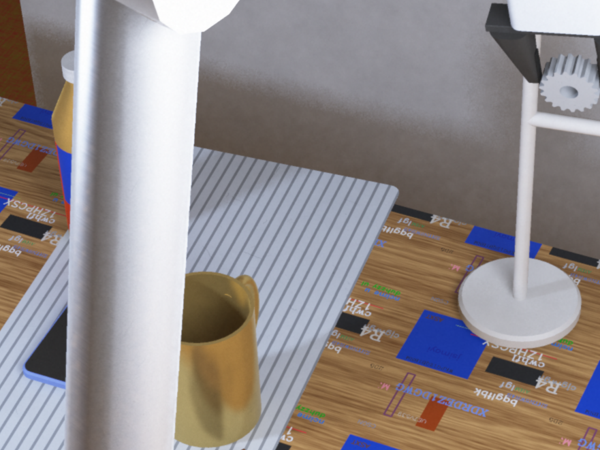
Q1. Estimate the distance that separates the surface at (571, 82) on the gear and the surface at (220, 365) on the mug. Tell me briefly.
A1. The distance is about 370mm.

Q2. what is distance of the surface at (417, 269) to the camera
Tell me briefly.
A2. About 1653mm.

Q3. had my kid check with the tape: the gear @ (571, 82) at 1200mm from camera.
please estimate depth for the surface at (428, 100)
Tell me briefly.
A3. It's 1979mm away.

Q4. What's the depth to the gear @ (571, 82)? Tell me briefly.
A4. It's 1200mm away.

